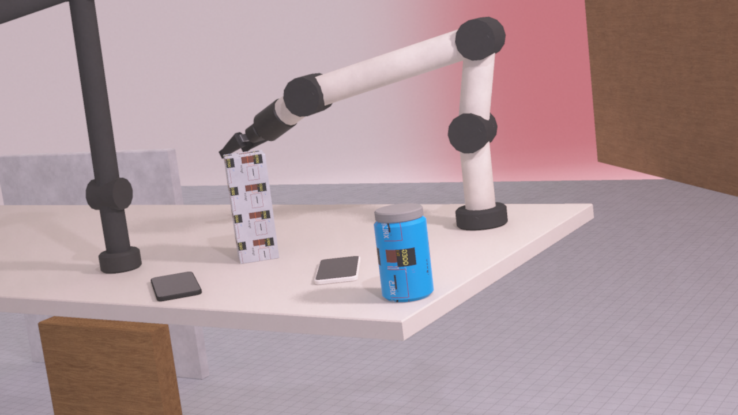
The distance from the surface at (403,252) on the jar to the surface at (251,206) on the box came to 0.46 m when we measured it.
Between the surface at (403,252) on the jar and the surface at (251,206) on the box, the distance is 0.46 m.
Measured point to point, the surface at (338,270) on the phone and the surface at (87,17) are 0.64 m apart.
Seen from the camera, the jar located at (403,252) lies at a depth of 1.61 m.
